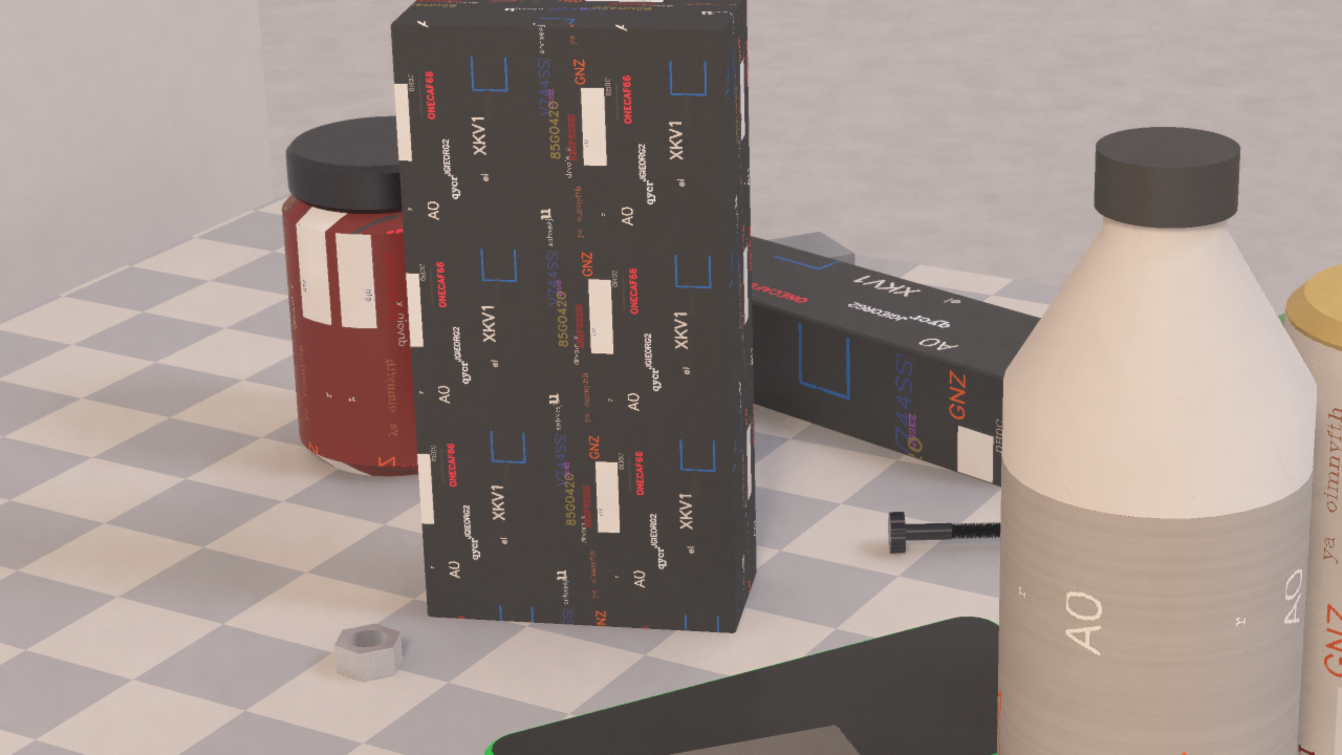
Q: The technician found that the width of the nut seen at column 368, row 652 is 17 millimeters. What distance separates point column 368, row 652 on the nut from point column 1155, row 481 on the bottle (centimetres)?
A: 24.7
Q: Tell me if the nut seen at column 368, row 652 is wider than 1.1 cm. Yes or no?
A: yes
